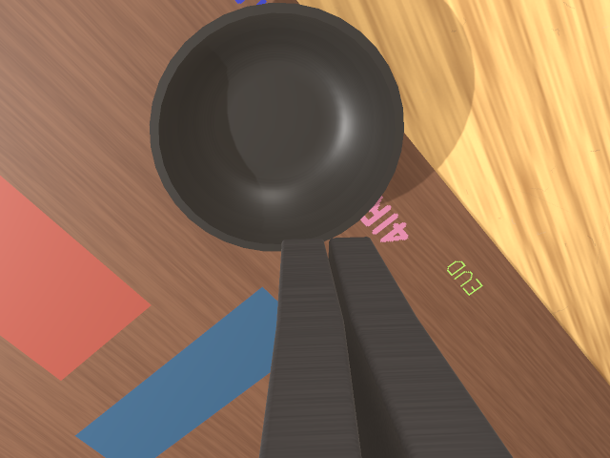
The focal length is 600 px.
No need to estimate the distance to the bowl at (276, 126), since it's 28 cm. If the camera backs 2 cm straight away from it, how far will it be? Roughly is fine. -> 30 cm.
